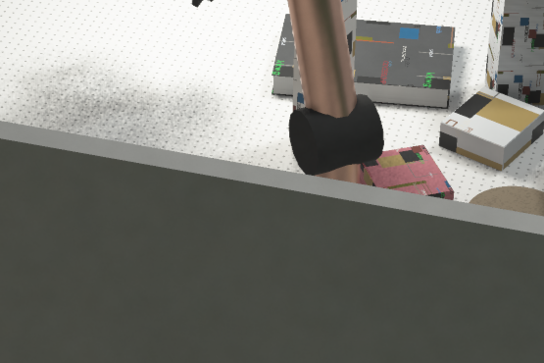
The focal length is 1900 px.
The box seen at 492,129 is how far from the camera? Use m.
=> Approx. 1.93m.
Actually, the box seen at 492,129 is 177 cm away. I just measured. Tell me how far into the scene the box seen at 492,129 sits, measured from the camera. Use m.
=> 1.77m.
